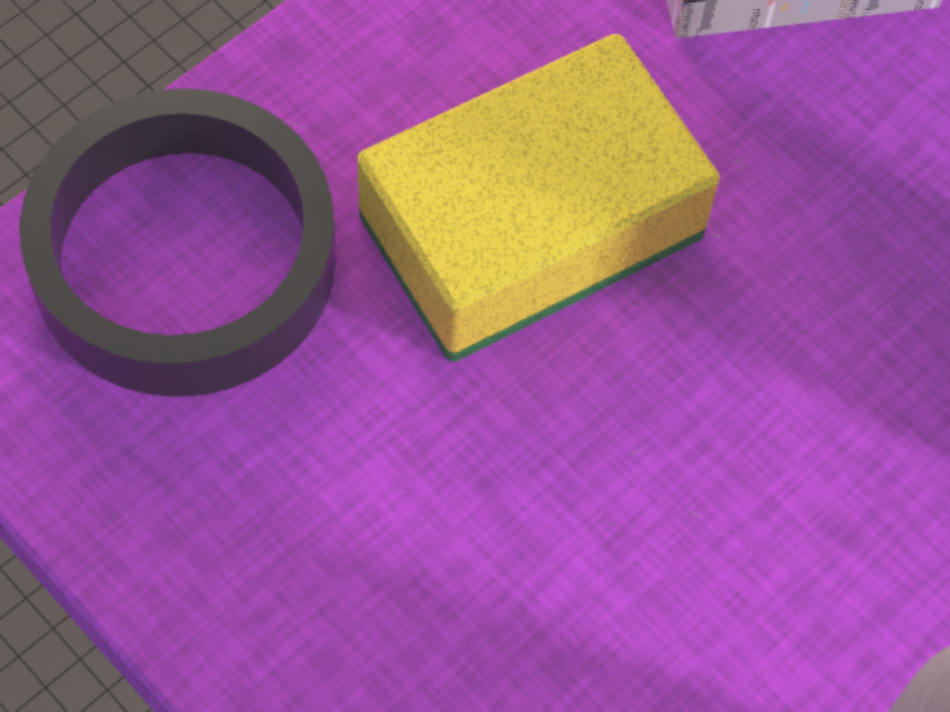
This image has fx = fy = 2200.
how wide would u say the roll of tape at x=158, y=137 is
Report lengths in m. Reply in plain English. 0.092 m or so.
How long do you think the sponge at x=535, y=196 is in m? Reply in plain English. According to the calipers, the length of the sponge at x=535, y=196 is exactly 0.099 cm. It looks closer to 0.099 m, so I'd double-check that 0.099 cm.
